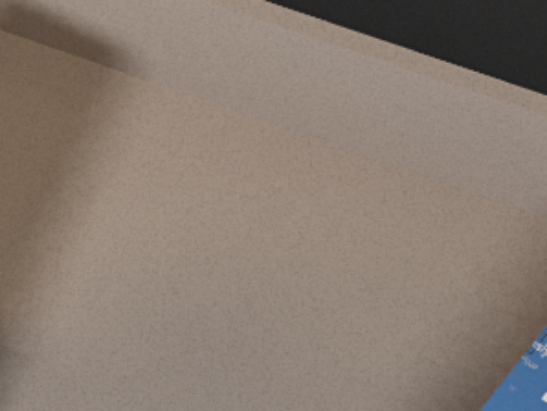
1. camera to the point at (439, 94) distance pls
approx. 0.885 meters
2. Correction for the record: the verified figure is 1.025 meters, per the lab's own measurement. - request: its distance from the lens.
1.025 meters
